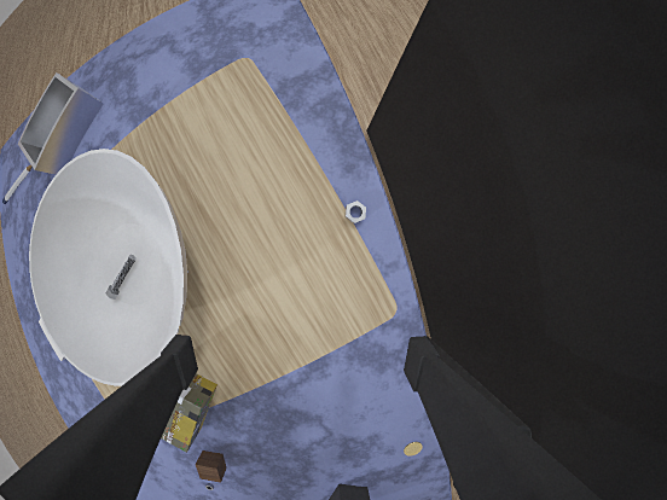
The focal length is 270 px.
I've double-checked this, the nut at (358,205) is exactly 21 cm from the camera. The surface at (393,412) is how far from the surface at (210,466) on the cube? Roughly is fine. It comes to 19 cm.
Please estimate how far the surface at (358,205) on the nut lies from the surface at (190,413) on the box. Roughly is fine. 22 cm
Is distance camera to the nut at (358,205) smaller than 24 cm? yes
